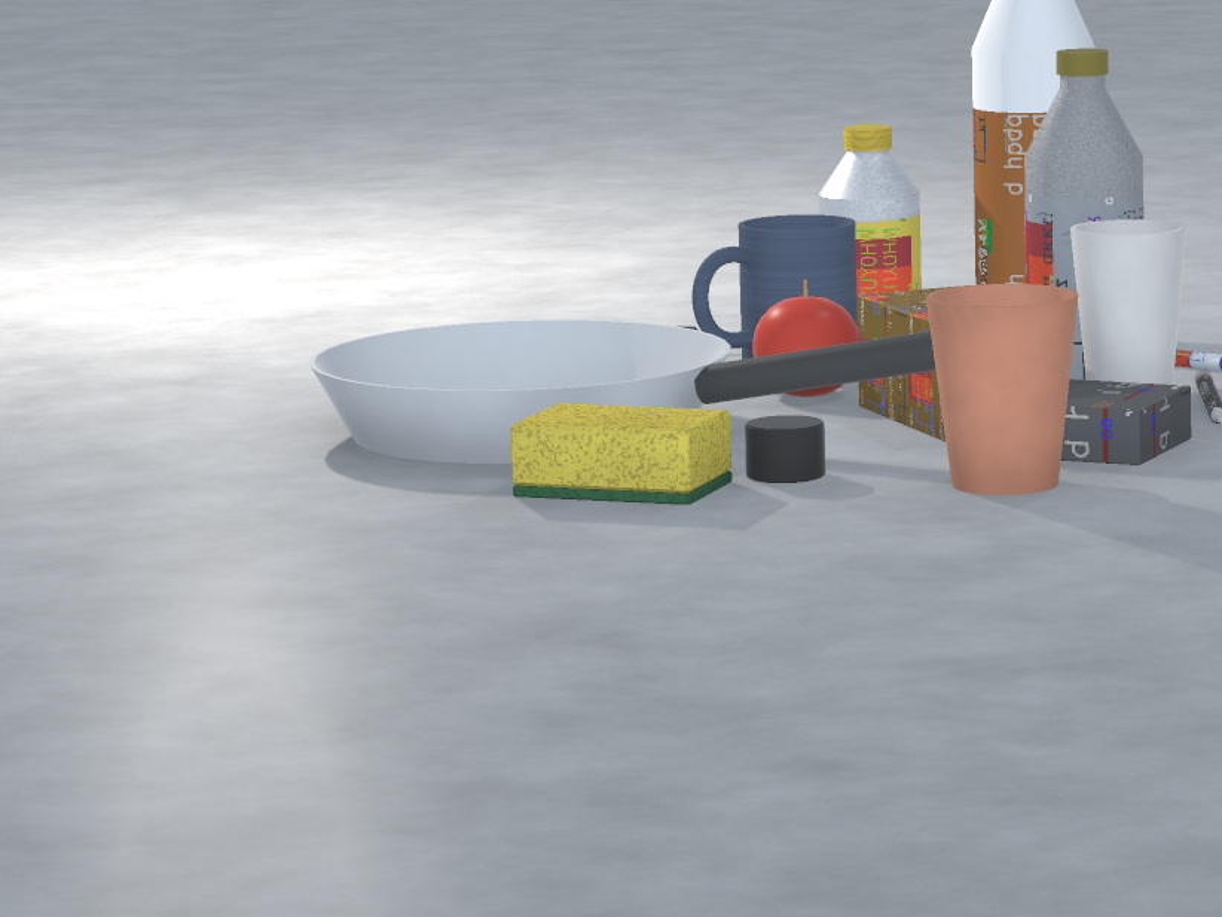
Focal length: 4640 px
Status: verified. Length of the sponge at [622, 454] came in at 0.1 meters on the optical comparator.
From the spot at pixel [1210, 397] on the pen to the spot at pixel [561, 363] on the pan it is 0.3 meters.
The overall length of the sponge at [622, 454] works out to 0.1 meters.
